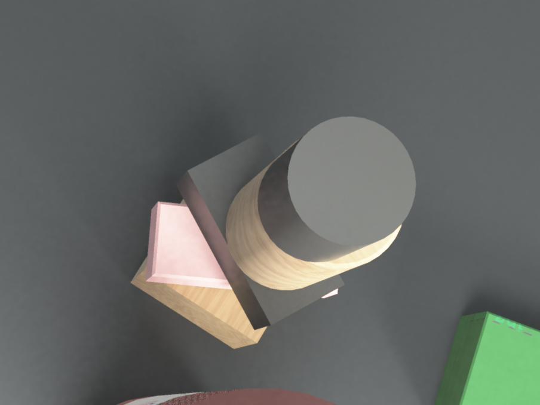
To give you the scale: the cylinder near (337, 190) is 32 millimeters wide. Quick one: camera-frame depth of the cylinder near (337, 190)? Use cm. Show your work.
True size: about 3.2 cm (given)
Edges: (309, 130), (361, 248)
Apparent size = sqrt((361 - 309)^2 + (248 - 130)^2) = 129 px
Focal length: about 1380 px
Depth = focal length * true size / apparent size = 1380 * 3.2 / 129 = 34.2 cm
